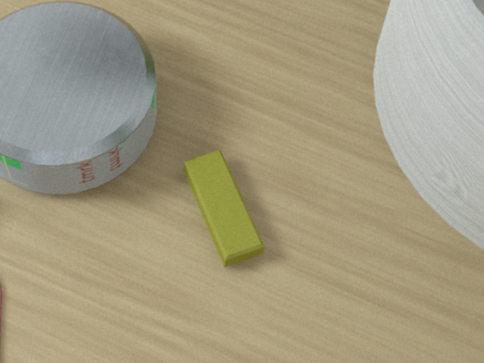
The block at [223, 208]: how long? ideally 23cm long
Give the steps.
Distance ≈ 38.2 cm
Edges: (201, 156), (245, 259)
Span in the image = √((245 - 201)² + (259 - 156)²) = 112 px
Focal length ≈ 890 px
Physical span = distance · span in the image / focal length = 38.2 · 112 / 890 = 4.8 cm
